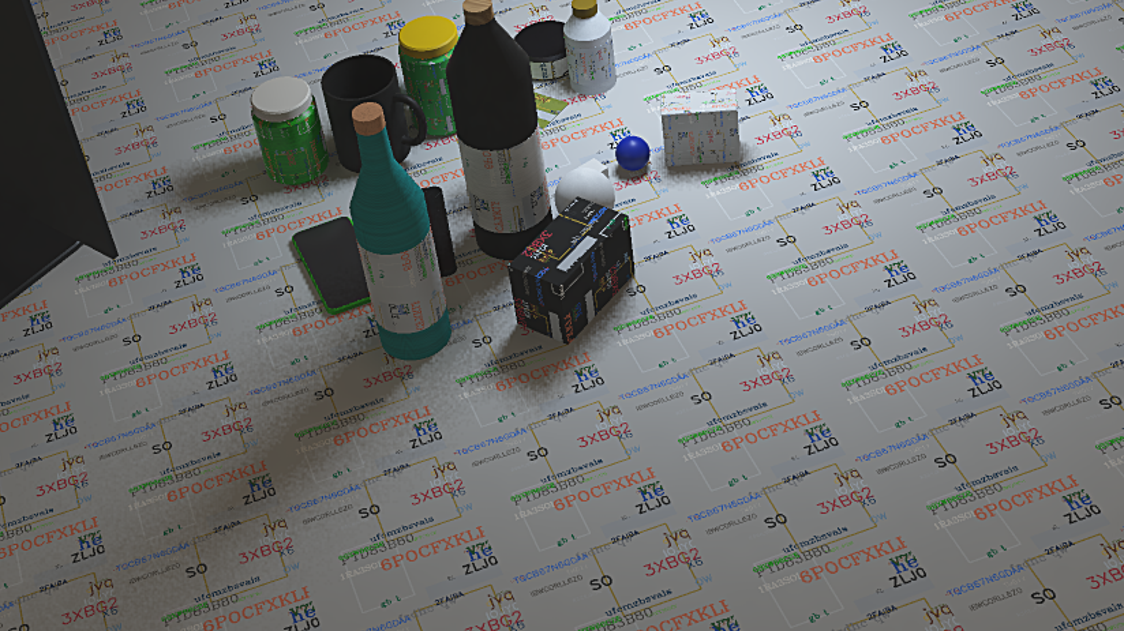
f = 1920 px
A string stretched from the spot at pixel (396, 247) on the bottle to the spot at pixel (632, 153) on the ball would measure 38 centimetres.
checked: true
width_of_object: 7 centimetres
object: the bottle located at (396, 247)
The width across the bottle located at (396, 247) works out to 7 centimetres.
